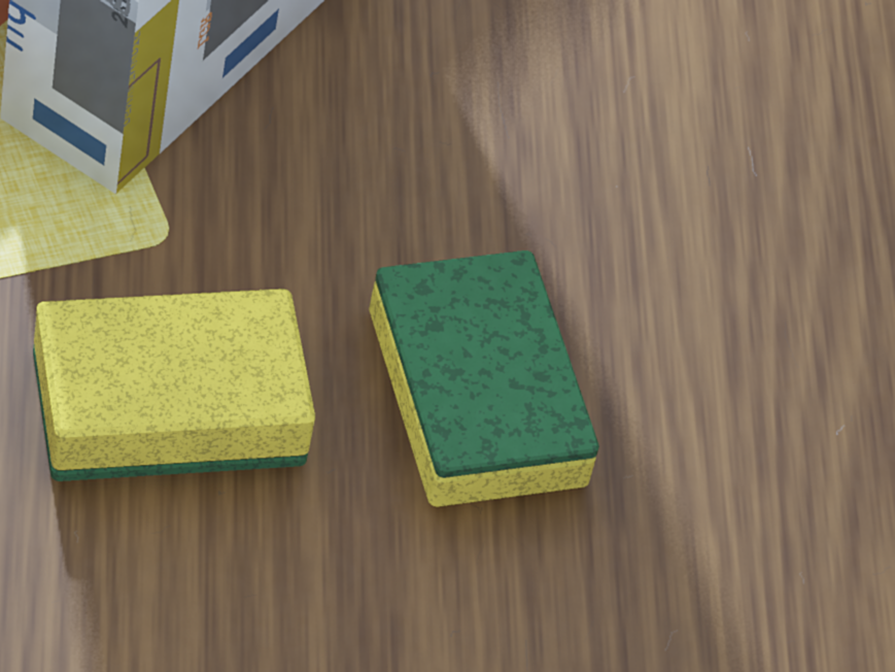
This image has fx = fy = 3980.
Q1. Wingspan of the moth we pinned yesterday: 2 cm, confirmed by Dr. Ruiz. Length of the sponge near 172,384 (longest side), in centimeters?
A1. 10

